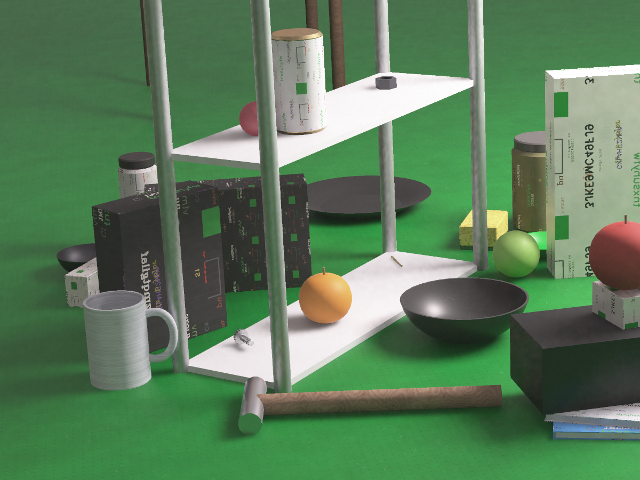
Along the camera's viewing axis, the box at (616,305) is 181 cm out.
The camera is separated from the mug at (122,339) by 195 cm.
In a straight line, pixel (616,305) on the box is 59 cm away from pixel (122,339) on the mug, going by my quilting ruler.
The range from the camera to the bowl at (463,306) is 216 cm.
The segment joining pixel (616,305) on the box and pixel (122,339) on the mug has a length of 59 cm.
